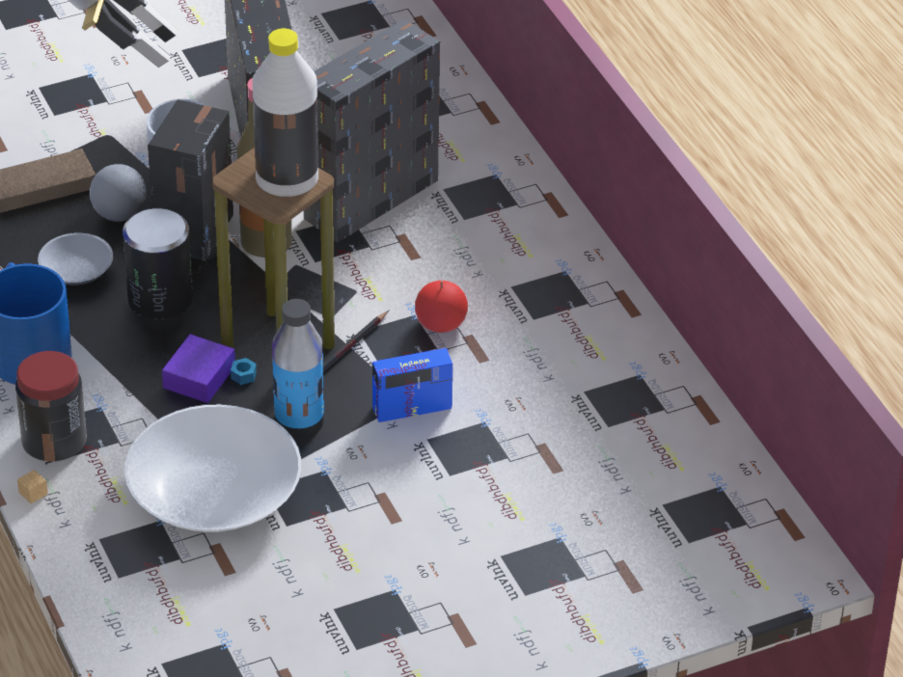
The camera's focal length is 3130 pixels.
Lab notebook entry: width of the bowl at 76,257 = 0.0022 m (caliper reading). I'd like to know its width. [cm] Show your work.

0.0022 m can't be right, so I'll go by the picture.
Depth ≈ 361.3 cm
Opposite edges: (38, 258), (112, 258)
Apparent size = 112 - 38 = 74 px
Actual size = depth · apparent size / focal length = 361.3 · 74 / 3130 = 8.5 cm
